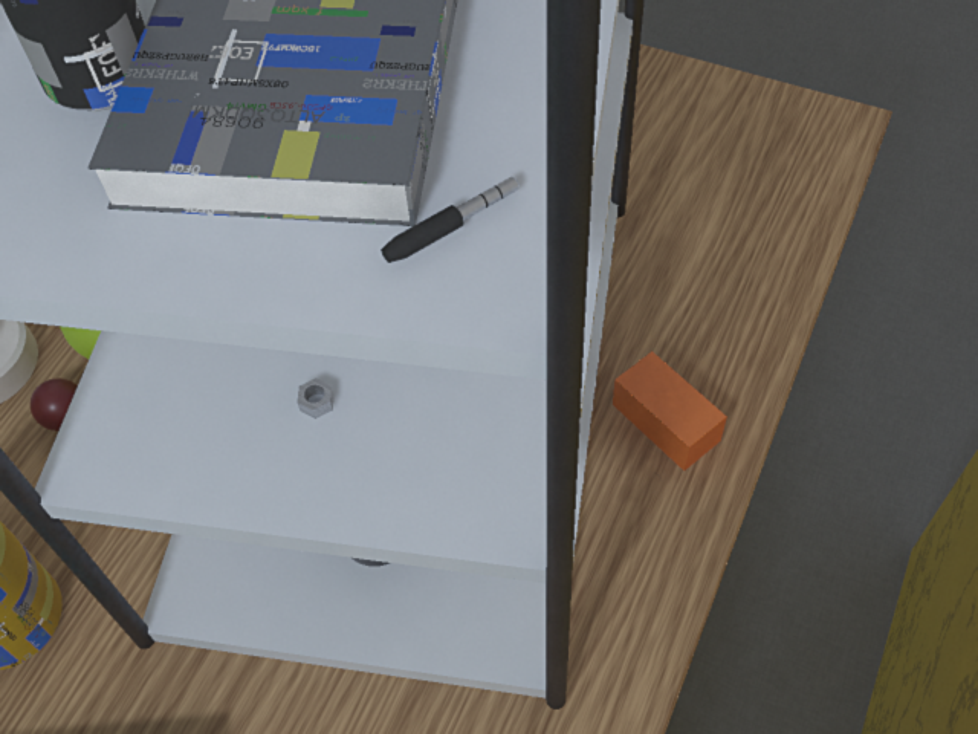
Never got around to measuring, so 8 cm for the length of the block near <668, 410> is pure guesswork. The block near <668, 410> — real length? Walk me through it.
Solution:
Depth ≈ 87.8 cm
Edge pixels: (627, 371), (711, 449)
Size in pixels = √((711 - 627)² + (449 - 371)²) = 115 px
Focal length ≈ 1130 px
Real size = depth × size in pixels / focal length = 87.8 × 115 / 1130 = 8.9 cm
